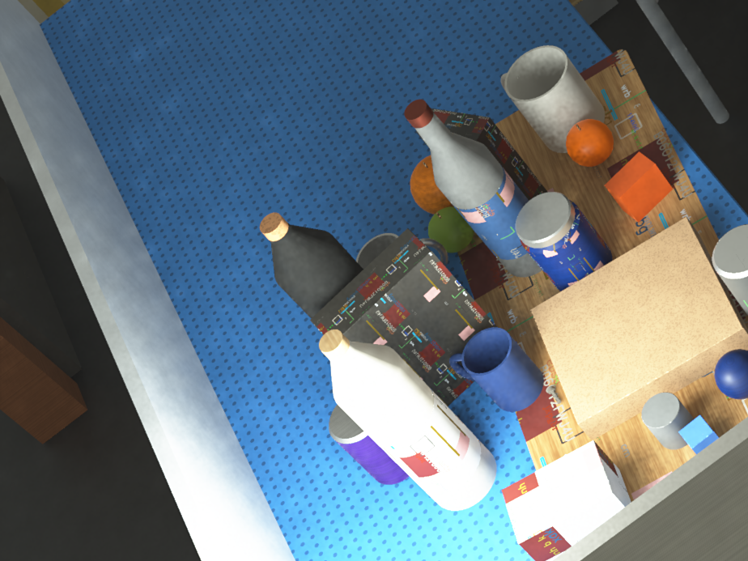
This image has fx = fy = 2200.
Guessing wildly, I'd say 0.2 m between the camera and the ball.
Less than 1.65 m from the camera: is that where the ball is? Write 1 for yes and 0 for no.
0
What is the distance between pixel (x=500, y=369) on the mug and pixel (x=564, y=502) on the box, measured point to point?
0.21 m
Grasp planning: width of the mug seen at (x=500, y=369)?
0.07 m
